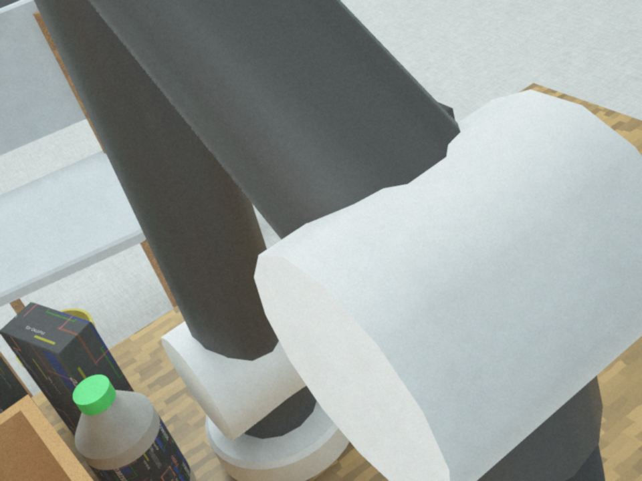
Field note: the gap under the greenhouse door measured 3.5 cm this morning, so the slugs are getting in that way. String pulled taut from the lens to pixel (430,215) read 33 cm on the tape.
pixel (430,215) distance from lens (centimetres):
33
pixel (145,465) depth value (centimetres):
86.9
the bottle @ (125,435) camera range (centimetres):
84.8
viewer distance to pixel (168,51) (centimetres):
40.5
